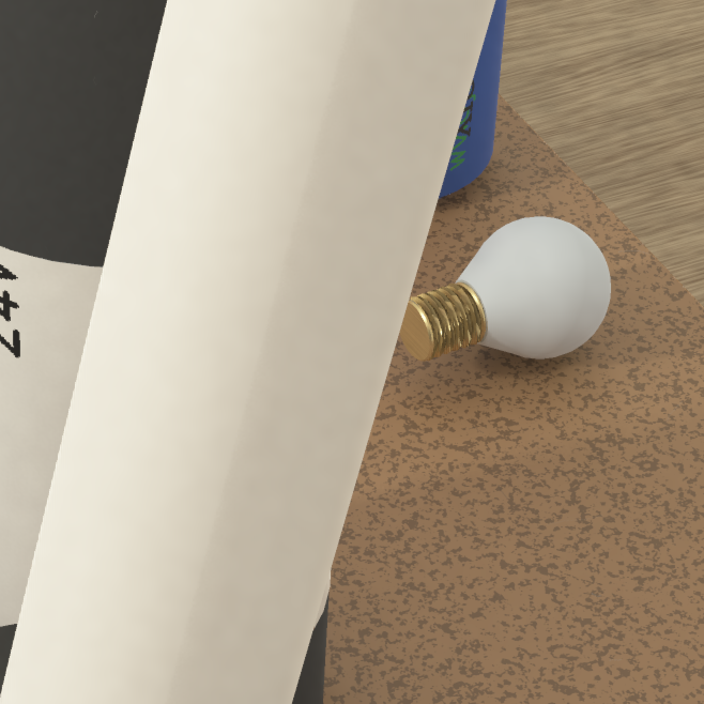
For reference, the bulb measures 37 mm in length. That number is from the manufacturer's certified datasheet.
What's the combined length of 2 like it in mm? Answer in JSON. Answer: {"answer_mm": 74}
